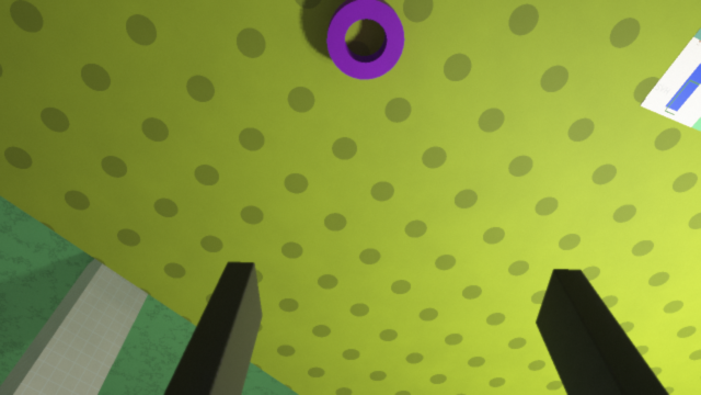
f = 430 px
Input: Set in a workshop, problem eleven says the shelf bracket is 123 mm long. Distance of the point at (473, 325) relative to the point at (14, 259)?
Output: 1740 mm.
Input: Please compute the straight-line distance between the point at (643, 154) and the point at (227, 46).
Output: 387 mm.
